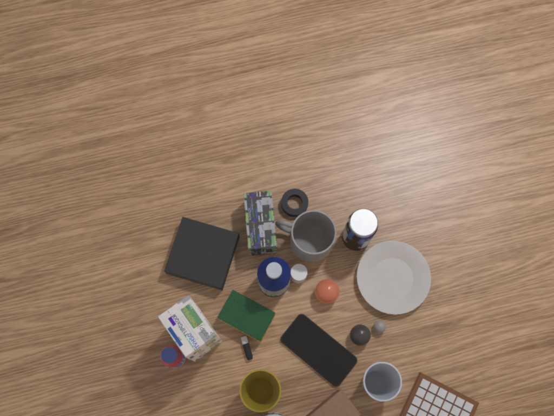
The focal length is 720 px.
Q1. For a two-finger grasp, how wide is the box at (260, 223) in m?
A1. 0.06 metres.

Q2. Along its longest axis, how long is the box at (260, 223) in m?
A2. 0.13 metres.

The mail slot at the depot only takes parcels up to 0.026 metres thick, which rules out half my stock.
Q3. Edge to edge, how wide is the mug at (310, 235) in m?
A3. 0.1 metres.

